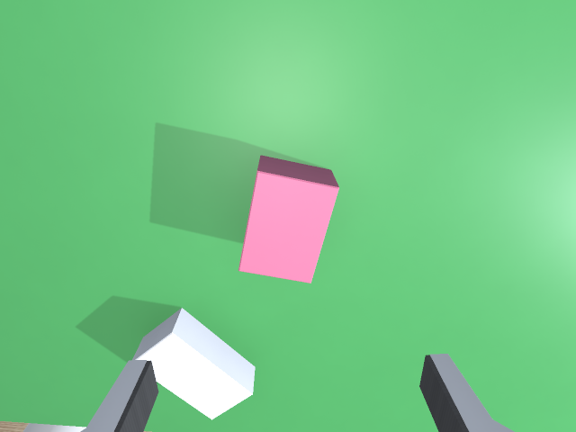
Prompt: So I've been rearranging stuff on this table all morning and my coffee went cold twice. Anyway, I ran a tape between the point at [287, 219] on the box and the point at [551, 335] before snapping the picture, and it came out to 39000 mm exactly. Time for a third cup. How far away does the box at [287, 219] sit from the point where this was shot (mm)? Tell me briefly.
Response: I'd estimate 215 mm.

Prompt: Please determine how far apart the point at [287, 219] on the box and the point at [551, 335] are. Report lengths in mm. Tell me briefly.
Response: Roughly 280 mm. The 39000 mm figure must have the wrong number or unit.

